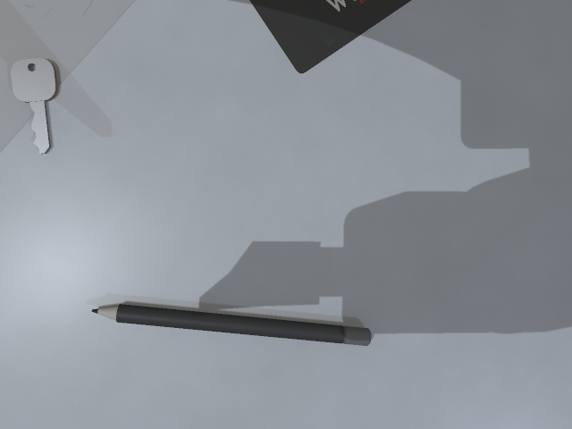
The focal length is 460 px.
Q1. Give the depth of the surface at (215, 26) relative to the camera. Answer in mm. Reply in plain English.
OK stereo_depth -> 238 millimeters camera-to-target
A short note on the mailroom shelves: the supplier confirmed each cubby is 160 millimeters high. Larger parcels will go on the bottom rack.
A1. 238 millimeters, as you mentioned.

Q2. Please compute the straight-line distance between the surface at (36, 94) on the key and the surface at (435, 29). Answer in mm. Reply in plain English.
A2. 209 millimeters

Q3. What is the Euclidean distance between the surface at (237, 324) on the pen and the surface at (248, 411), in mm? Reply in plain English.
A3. 50 millimeters

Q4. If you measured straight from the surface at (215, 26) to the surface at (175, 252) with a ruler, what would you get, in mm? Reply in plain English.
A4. 119 millimeters

